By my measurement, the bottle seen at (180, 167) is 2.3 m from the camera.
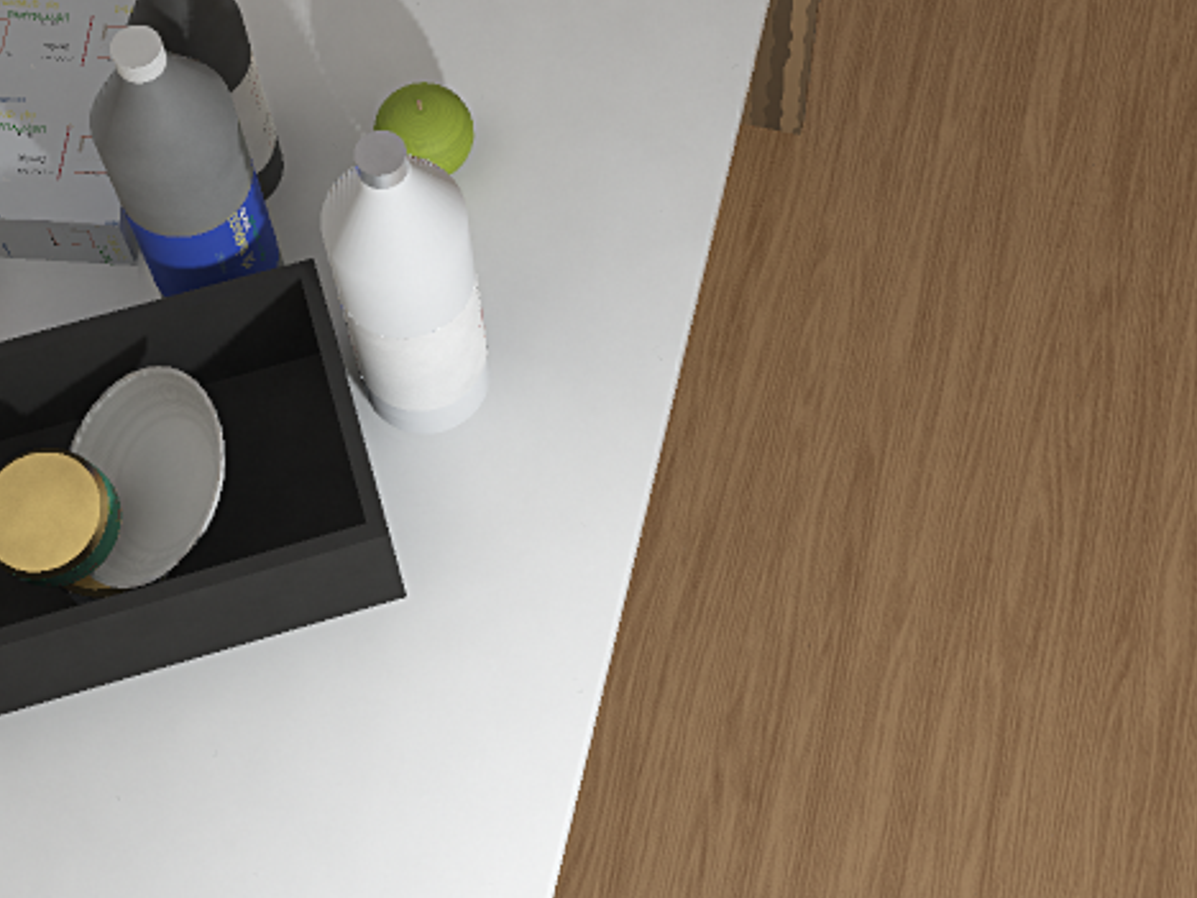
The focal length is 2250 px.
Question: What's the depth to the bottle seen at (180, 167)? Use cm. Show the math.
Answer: Distance from the camera = 230.0 cm (your figure)
So the depth is 230.0 cm.
